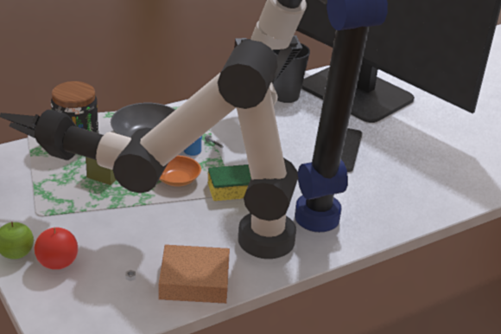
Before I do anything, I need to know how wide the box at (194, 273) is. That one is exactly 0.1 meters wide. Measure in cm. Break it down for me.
Actual size: about 10.0 cm (your figure)
Answer: 10.0 cm
